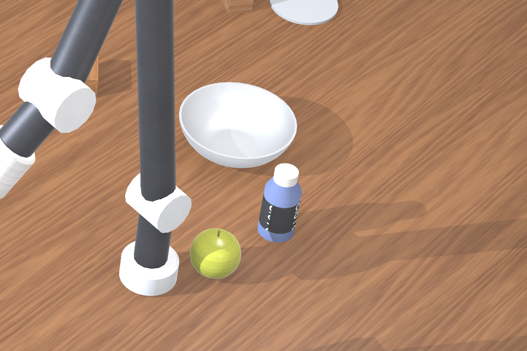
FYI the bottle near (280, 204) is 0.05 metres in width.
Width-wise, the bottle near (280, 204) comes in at 0.05 metres.
